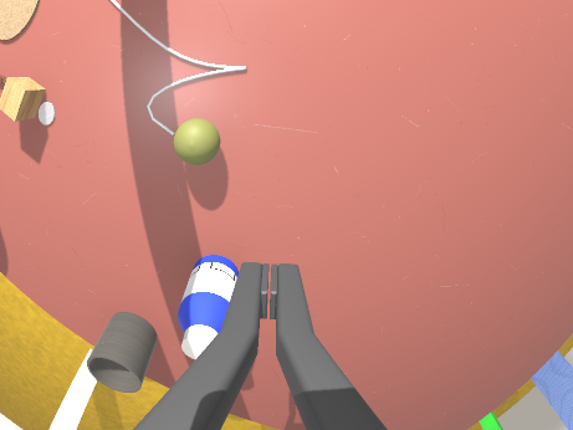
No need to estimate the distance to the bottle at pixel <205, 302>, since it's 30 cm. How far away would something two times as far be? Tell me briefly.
Going by the figure you gave, it's 60 cm.

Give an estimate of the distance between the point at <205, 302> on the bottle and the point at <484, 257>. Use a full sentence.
The direct distance between the point at <205, 302> on the bottle and the point at <484, 257> works out to 48.4 cm.

